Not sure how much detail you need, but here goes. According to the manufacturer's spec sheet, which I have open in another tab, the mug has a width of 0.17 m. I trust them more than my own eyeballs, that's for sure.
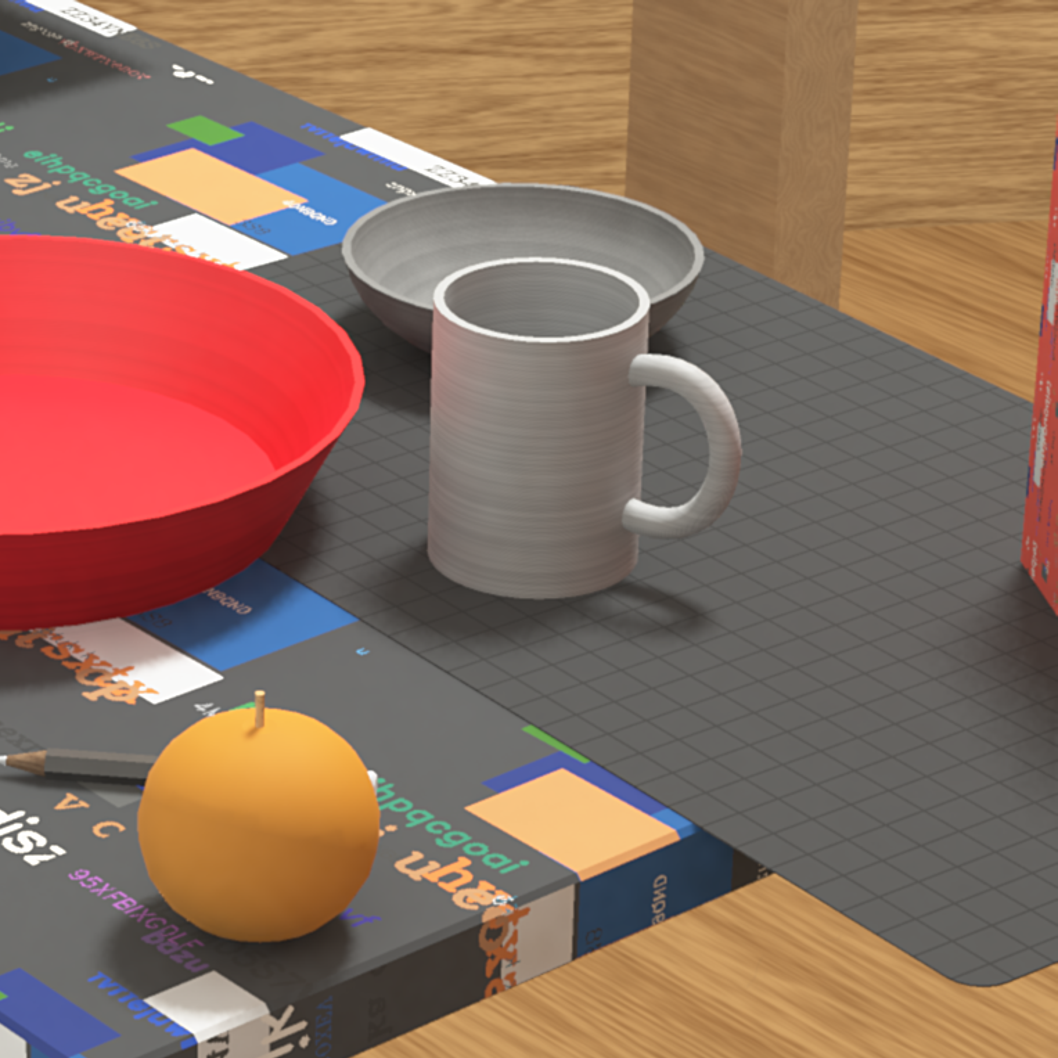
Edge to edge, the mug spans 0.17 m.
